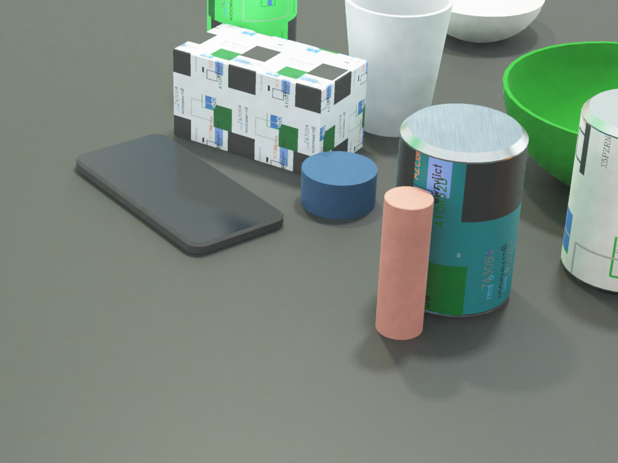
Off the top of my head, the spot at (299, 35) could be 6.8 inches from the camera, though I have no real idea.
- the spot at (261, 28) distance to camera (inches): 42
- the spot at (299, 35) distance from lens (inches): 48.6
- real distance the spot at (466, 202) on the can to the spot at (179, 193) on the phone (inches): 9.1
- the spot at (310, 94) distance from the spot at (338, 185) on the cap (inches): 2.9
